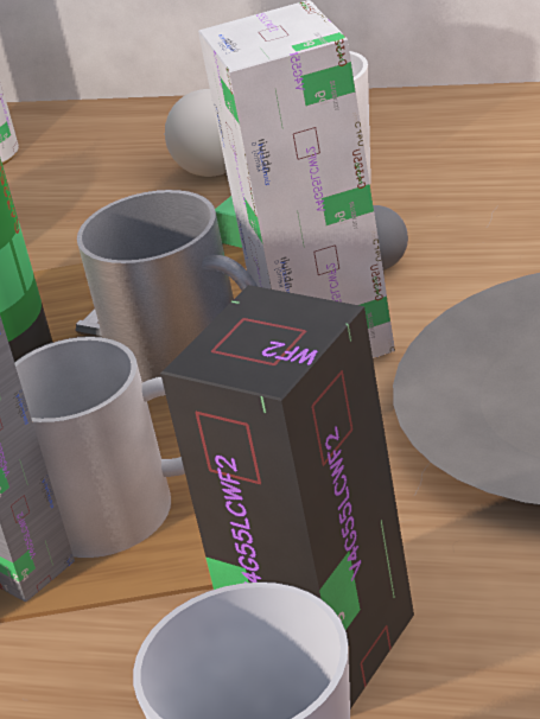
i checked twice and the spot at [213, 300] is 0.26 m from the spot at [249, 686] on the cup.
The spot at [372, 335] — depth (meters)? 0.776
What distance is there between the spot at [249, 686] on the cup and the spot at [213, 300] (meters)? 0.26
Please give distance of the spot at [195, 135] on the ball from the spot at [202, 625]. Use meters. 0.455
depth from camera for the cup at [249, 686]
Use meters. 0.556
